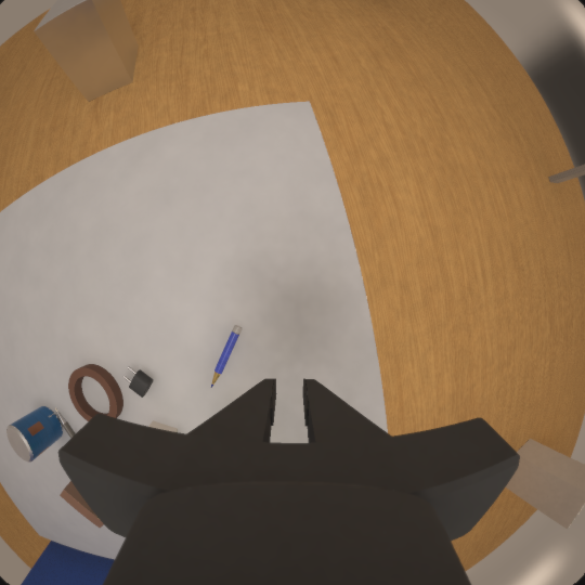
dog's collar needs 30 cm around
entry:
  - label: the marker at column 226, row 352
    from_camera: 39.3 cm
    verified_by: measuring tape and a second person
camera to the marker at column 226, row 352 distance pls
39.3 cm

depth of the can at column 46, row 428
29.3 cm

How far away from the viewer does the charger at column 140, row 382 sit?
35.9 cm

